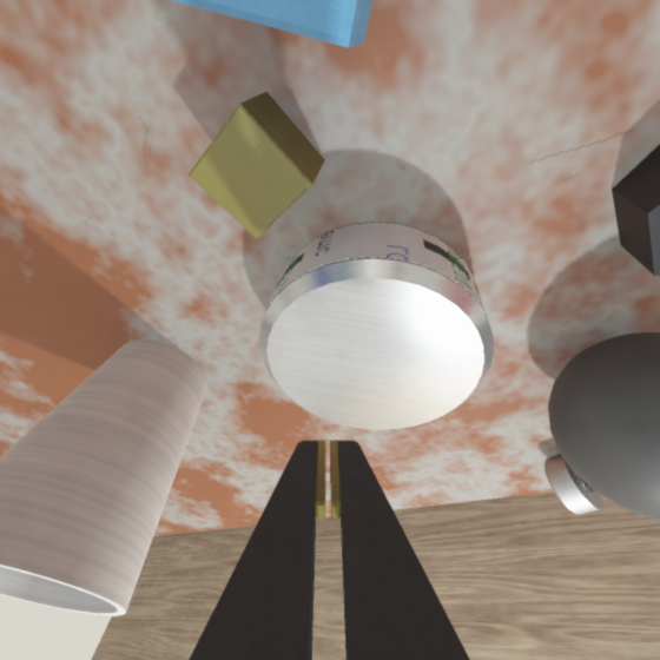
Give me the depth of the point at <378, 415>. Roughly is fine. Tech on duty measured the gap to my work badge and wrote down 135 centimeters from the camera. 14 centimeters
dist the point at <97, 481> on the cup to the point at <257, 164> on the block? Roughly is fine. 12 centimeters
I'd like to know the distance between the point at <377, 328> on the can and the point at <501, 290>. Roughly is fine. 6 centimeters
